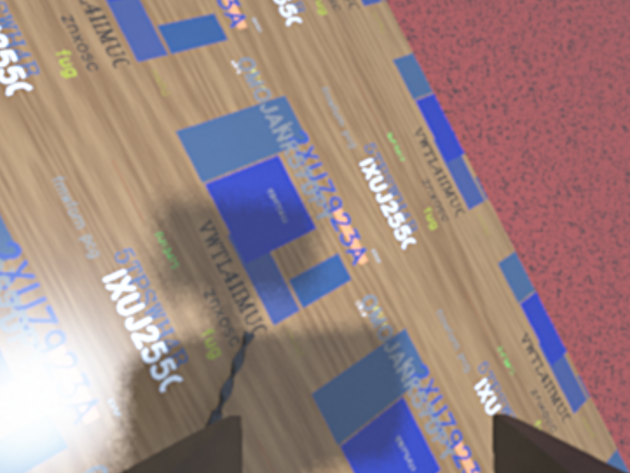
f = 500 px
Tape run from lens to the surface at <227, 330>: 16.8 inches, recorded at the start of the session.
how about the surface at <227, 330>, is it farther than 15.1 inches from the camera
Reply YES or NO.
YES
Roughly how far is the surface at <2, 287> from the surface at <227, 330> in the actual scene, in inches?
6.5
